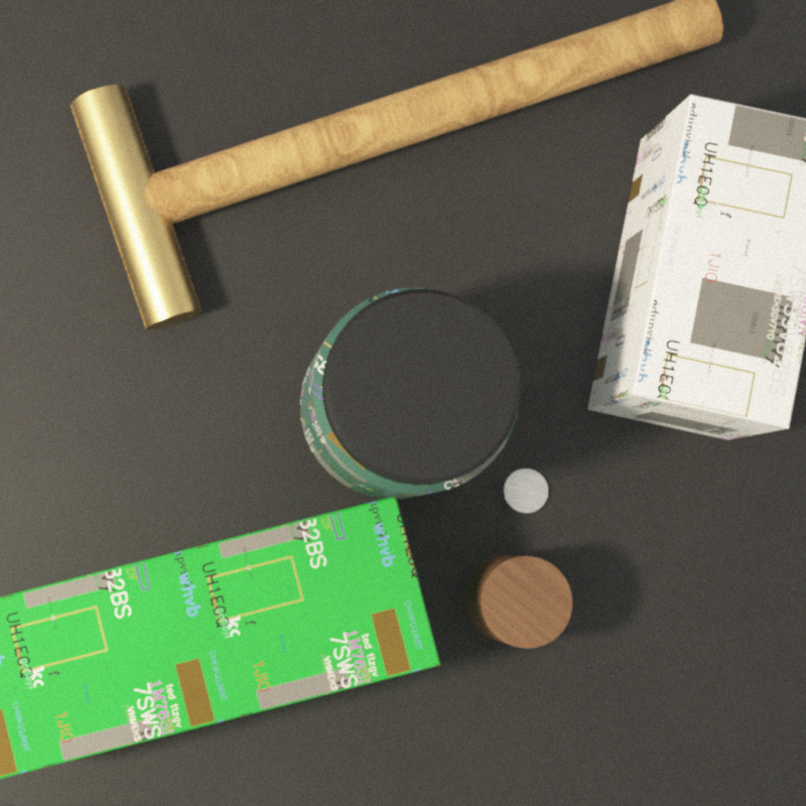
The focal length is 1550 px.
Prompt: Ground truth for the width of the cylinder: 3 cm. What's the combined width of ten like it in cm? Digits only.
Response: 30

